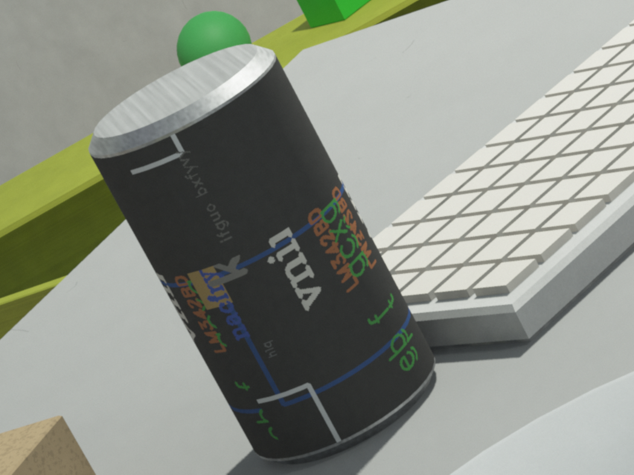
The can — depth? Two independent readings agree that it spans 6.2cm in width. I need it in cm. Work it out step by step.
Real size = 6.2 cm (your figure)
Edges: (174, 306), (356, 208)
Apparent size = sqrt((356 - 174)**2 + (306 - 208)**2) = 207 px
Focal length ~ 2720 px
Distance = focal length * real size / apparent size = 2720 * 6.2 / 207 = 81.5 cm
